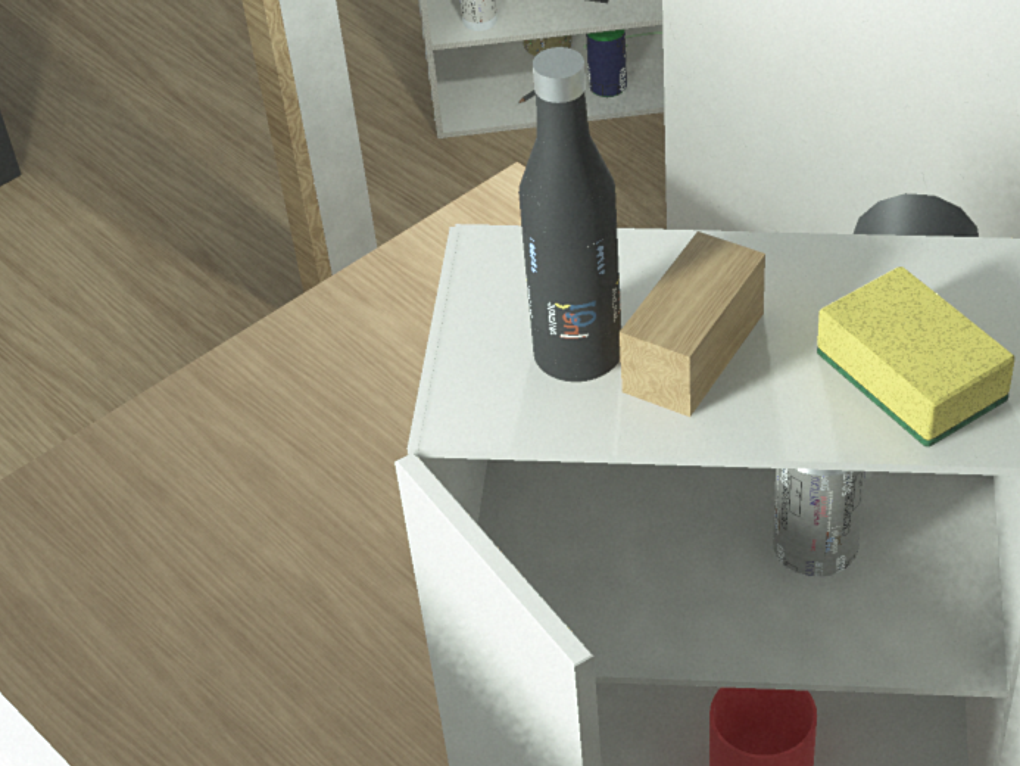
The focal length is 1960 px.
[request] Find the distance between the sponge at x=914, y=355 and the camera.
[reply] about 1254 mm
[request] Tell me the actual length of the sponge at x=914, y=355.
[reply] about 119 mm
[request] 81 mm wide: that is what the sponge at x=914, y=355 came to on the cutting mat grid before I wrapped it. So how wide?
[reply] 81 mm
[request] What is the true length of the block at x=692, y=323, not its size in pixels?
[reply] about 123 mm
